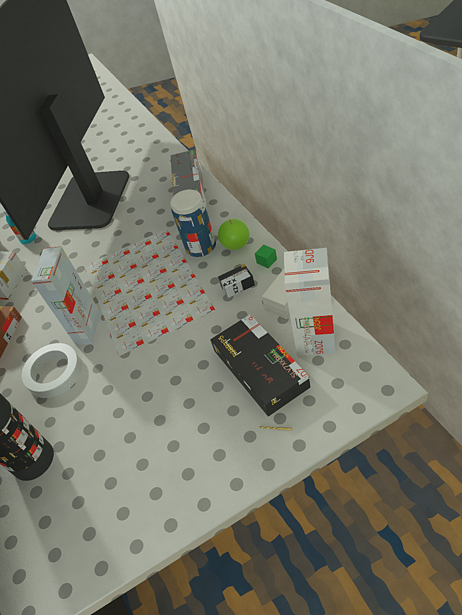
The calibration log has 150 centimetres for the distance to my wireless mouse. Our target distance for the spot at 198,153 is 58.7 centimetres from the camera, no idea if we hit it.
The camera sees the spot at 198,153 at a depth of 249.1 centimetres.
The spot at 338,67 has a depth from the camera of 117.9 centimetres.
